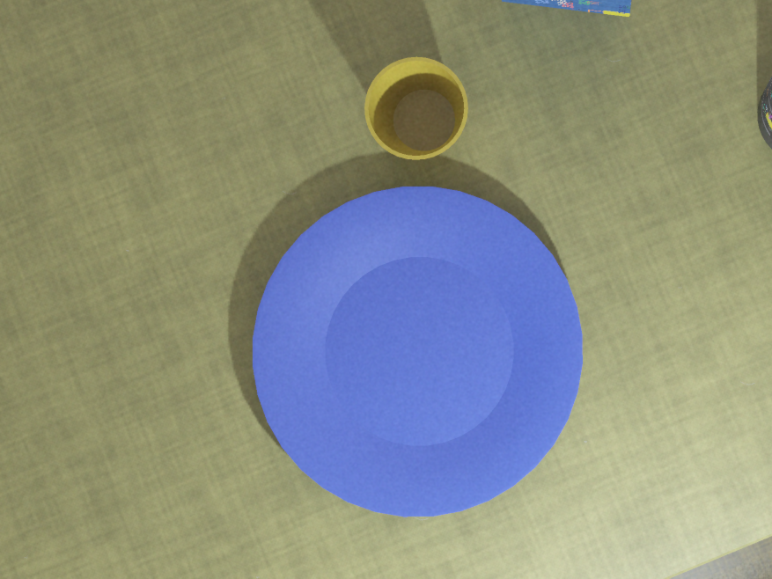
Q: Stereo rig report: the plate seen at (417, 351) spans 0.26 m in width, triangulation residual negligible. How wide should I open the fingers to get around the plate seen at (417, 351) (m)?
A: 0.26
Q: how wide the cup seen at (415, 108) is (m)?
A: 0.08
